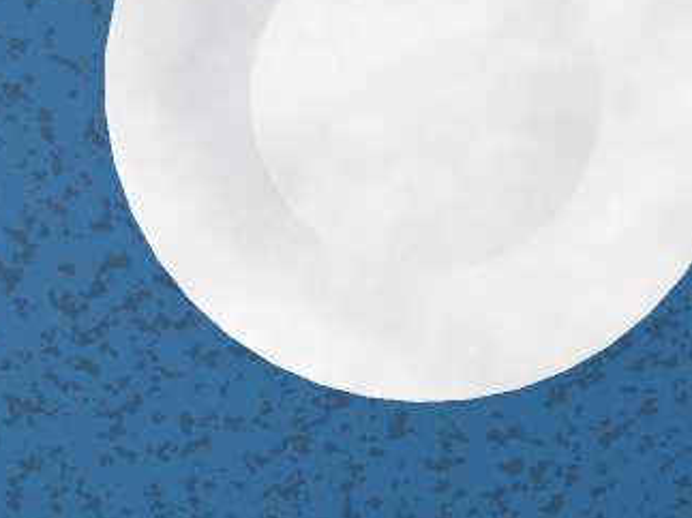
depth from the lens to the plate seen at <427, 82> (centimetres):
36
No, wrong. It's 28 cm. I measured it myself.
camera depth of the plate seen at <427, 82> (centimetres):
28
